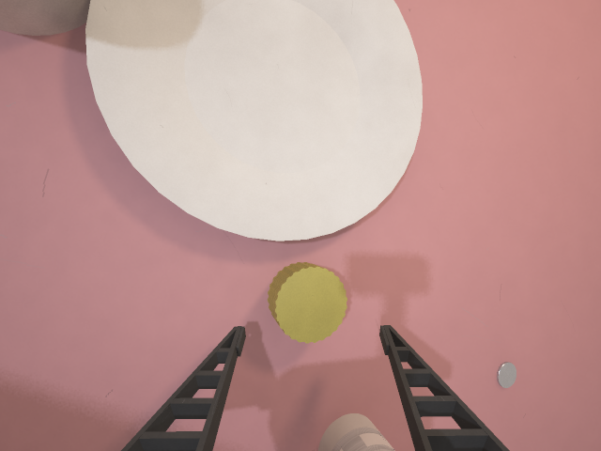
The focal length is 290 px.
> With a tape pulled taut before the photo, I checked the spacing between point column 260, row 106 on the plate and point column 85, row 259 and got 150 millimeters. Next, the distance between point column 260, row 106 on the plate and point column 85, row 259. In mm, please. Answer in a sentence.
The direct distance between point column 260, row 106 on the plate and point column 85, row 259 works out to 150 millimeters.
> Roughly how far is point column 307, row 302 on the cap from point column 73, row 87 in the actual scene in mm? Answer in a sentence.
A straight line from point column 307, row 302 on the cap to point column 73, row 87 would be 196 millimeters long.
